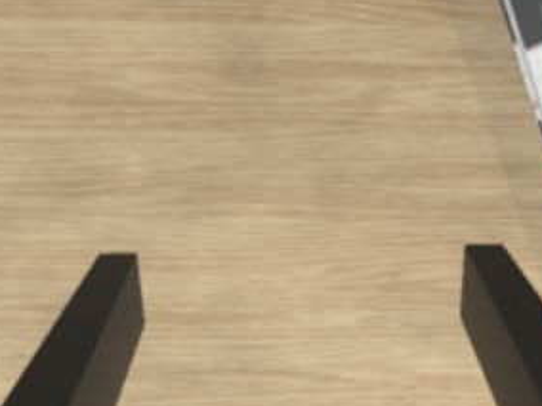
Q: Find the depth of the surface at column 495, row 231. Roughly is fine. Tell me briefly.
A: Somewhere near 32cm.
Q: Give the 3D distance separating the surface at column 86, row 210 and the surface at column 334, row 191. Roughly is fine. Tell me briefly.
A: roughly 11cm
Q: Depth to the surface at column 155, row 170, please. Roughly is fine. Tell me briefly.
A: Roughly 30cm from the viewpoint.
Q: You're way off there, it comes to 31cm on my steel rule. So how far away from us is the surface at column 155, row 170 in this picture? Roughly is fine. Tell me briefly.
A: 31cm.
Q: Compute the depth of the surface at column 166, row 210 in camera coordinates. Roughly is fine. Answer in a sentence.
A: That's 32cm.
